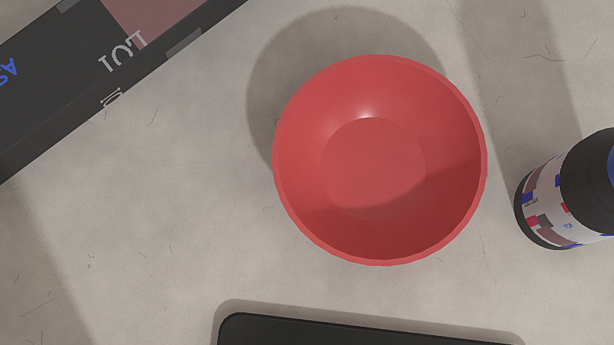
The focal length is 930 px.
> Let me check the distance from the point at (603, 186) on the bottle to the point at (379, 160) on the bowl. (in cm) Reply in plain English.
About 12.8 cm.
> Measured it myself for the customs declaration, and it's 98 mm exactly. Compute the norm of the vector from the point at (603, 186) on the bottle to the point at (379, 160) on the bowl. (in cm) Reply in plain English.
Based on your figure, 9.8 cm.
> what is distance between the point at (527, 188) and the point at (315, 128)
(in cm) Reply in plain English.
8.1 cm
